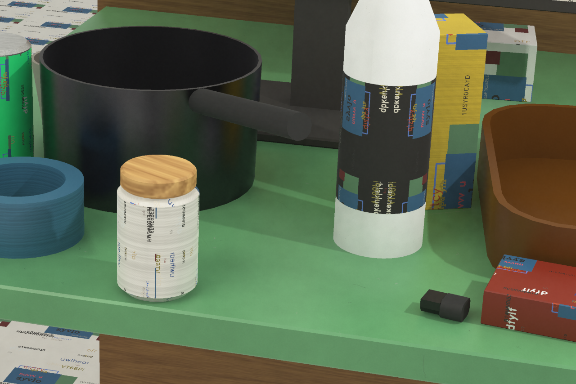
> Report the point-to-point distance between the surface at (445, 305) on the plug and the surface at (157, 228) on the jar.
22.5 centimeters
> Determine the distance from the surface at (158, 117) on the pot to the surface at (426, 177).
23.2 centimeters
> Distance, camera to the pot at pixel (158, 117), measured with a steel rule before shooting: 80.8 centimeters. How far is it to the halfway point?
40.4 centimeters
